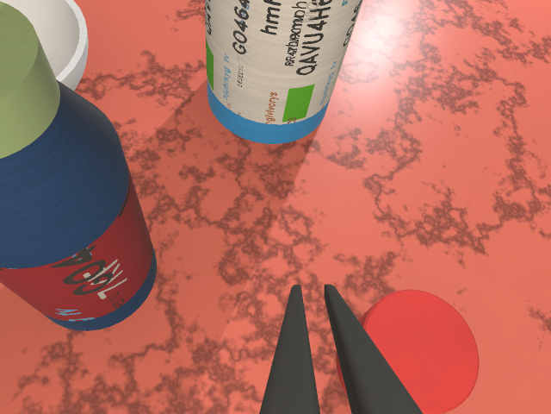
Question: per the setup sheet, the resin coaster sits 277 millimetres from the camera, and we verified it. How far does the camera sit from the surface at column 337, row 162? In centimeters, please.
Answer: 21.3 cm

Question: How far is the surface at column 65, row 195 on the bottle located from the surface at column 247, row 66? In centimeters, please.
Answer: 9.9 cm

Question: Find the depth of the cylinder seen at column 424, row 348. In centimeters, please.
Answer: 14 cm

